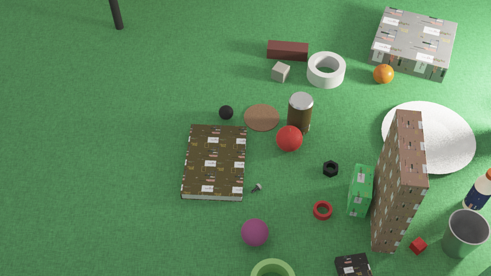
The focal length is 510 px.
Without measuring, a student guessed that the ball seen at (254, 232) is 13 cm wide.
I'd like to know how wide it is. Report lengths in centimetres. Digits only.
6.5

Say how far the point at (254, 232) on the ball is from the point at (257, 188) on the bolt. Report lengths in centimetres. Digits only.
16.2

